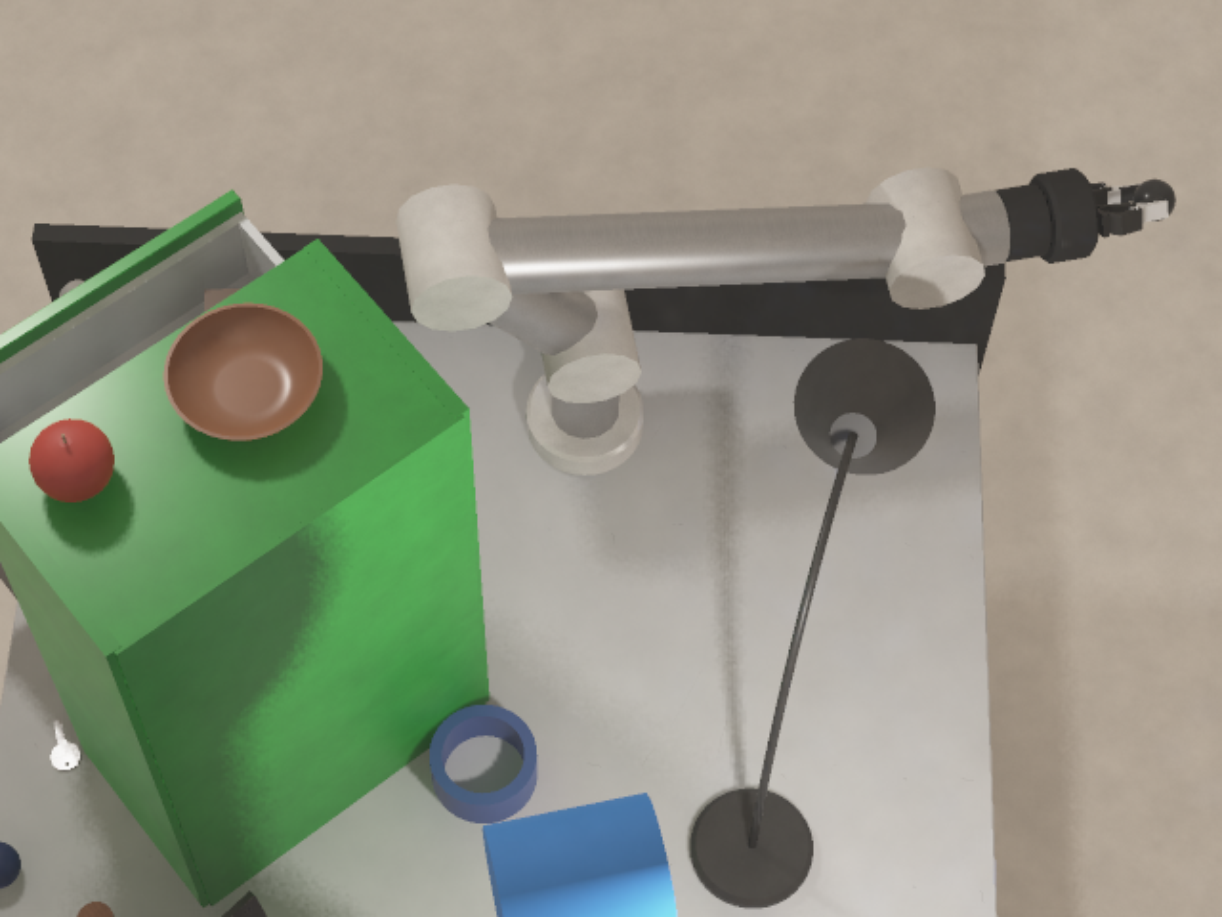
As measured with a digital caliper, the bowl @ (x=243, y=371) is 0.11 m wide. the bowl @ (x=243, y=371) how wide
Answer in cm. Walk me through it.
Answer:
True size ≈ 11.0 cm (given)
So the width is 11.0 cm.
